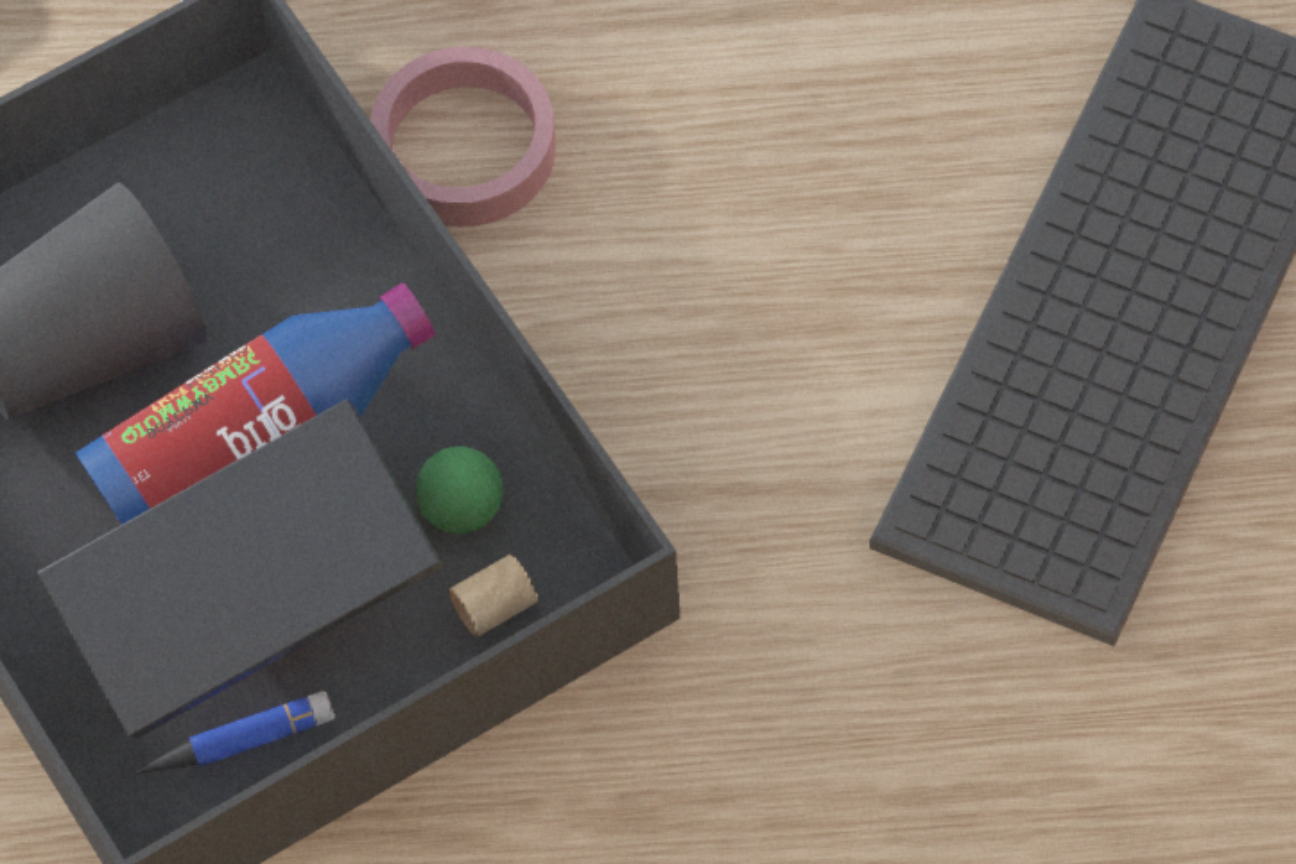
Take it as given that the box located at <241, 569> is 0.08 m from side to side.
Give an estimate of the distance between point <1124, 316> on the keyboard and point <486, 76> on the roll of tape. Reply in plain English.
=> I get 0.32 m.
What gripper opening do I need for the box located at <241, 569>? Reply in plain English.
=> Using the given value, 0.08 m.
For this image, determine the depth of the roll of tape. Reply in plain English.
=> That's 1.93 m.
